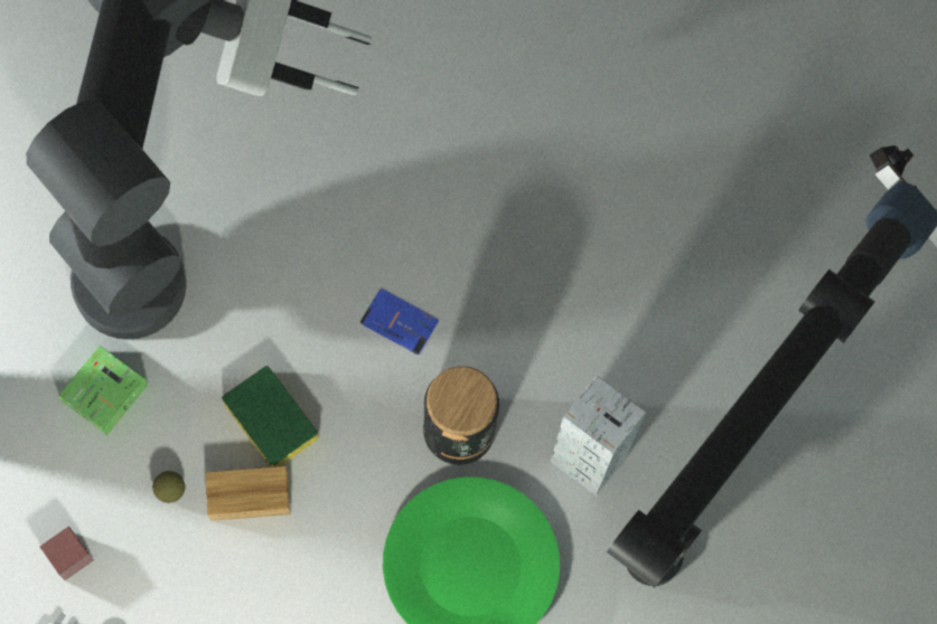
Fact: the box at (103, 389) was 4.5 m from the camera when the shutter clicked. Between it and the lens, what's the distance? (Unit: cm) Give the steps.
Distance ≈ 450.0 cm (given)
Answer: 450.0 cm
